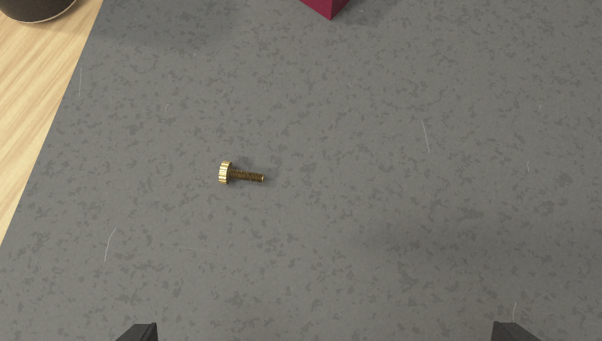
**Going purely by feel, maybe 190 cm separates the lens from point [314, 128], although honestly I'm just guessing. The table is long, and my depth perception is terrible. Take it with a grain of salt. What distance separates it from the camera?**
Around 19.8 cm

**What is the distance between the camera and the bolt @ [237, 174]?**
Around 18.3 cm

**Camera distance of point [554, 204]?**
Around 18.4 cm

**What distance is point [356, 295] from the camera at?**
Around 17.2 cm

